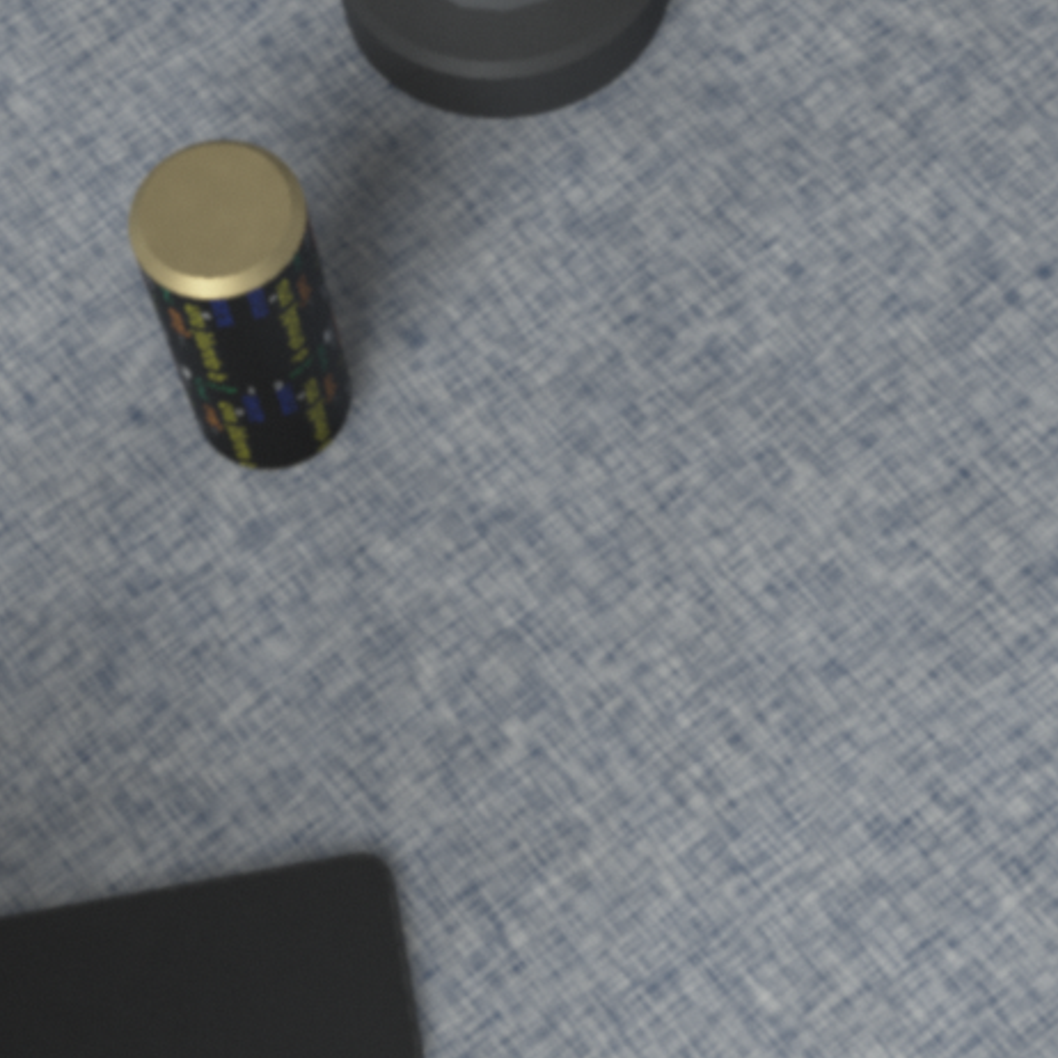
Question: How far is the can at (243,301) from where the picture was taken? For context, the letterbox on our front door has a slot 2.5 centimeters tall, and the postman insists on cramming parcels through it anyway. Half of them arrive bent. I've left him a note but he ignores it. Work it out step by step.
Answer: Real span ≈ 5.1 cm
Edge pixels: (161, 326), (325, 284)
Span in the image = √((325 − 161)² + (326 − 284)²) = 169 px
Focal length ≈ 2920 px
Distance = focal length × real span ÷ span in the image = 2920 × 5.1 ÷ 169 = 88.1 cm
